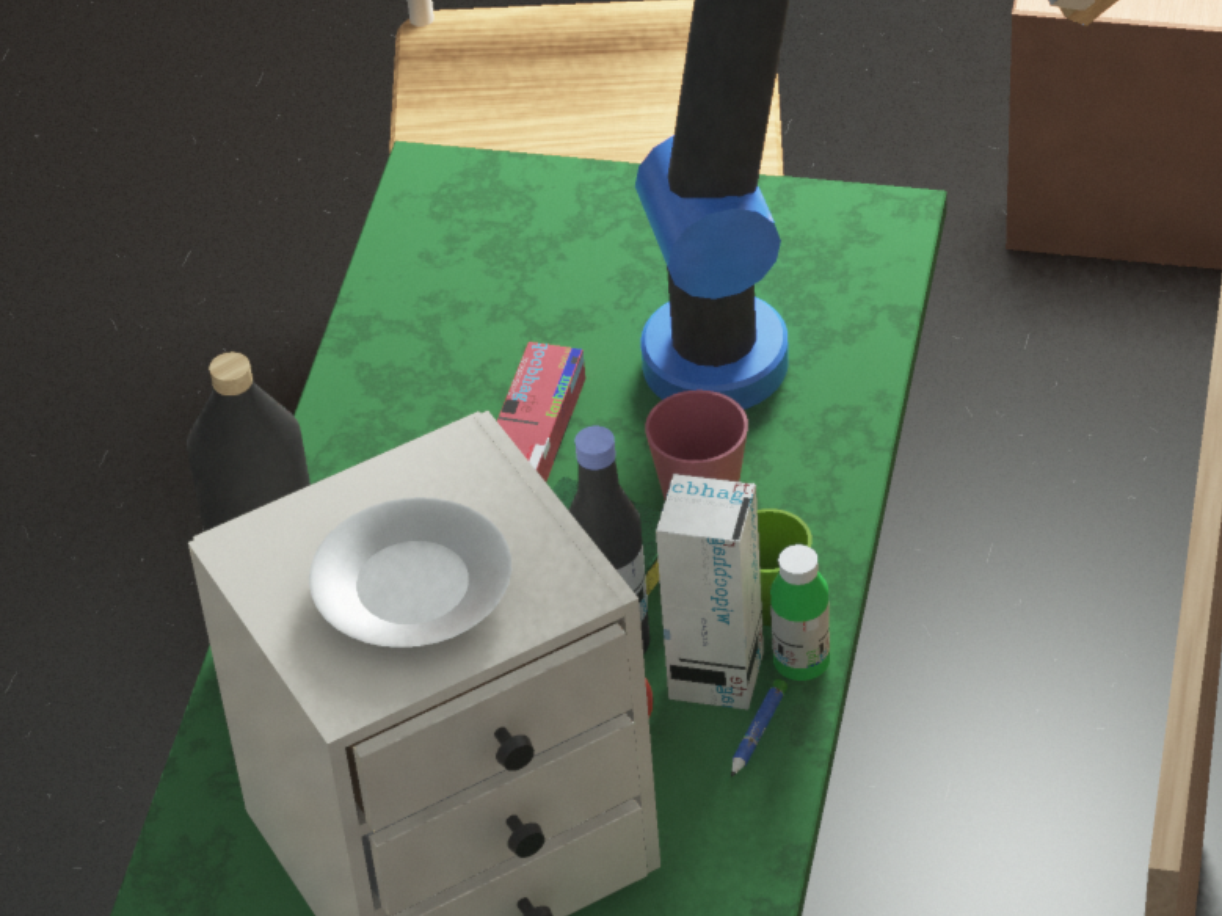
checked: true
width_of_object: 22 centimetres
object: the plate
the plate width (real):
22 centimetres
